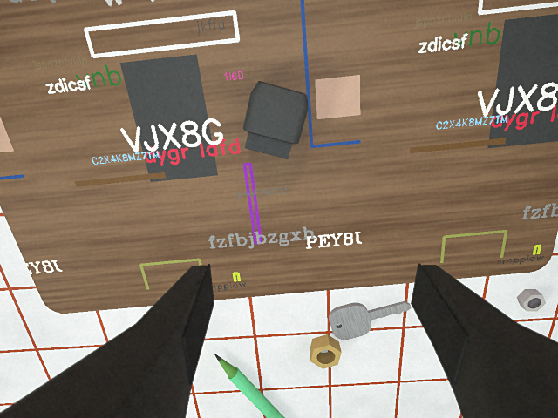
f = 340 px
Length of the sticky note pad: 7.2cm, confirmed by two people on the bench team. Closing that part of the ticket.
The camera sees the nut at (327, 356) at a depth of 24.2cm.
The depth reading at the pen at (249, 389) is 24.8cm.
